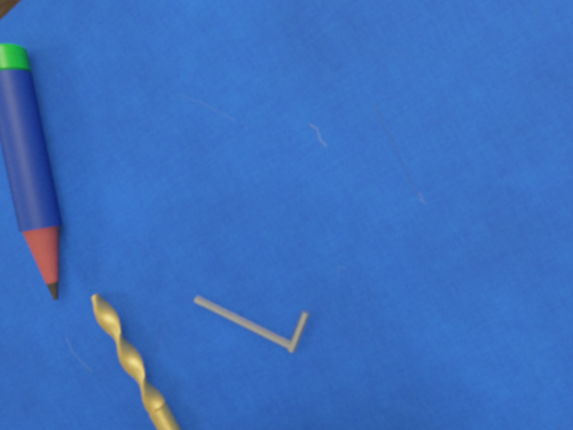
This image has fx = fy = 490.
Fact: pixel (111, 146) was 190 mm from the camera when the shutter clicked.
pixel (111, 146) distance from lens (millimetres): 190
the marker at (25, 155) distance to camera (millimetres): 186
